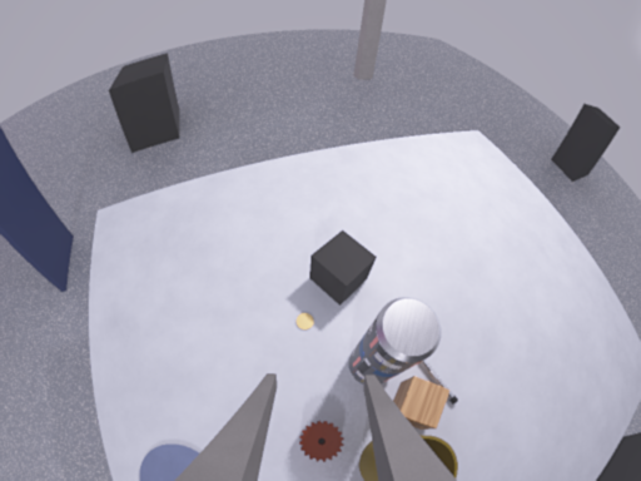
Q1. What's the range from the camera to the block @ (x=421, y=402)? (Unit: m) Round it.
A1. 0.24

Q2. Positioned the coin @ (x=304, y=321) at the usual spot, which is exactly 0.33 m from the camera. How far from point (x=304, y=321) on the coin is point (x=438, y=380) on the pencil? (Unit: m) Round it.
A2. 0.18

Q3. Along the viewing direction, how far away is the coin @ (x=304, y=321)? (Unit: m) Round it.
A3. 0.33

